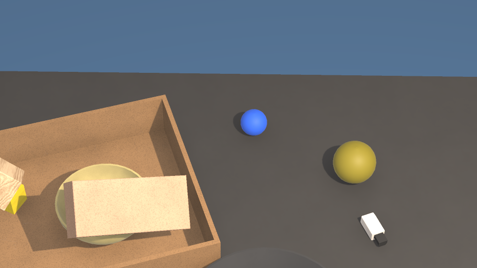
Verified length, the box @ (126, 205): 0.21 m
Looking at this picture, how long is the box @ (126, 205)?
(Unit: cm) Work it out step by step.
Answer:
Real span = 21.0 cm (given)
So the length is 21.0 cm.
